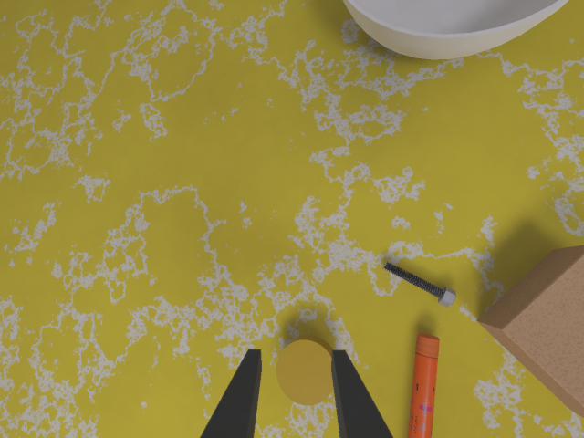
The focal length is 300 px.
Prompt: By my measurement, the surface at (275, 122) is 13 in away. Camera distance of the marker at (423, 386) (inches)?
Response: It's 9.2 in away.

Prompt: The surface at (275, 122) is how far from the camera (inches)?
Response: The depth is 13 in.

